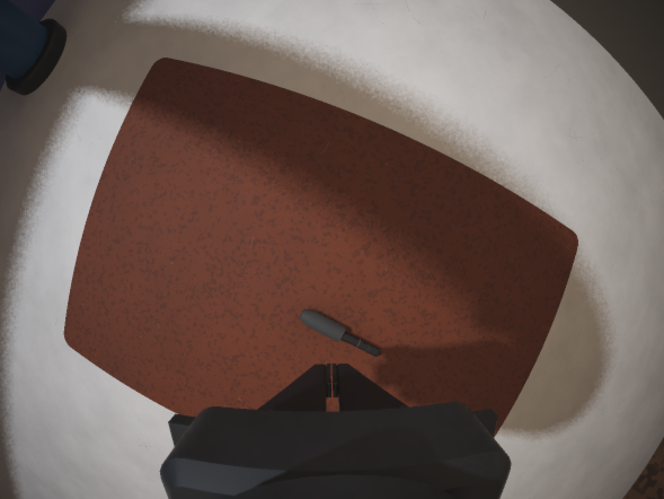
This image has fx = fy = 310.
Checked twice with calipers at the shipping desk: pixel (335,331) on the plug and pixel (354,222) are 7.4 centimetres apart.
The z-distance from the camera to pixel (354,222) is 21.2 centimetres.
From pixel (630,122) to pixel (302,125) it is 37.3 centimetres.
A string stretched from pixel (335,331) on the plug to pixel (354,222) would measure 7.4 centimetres.
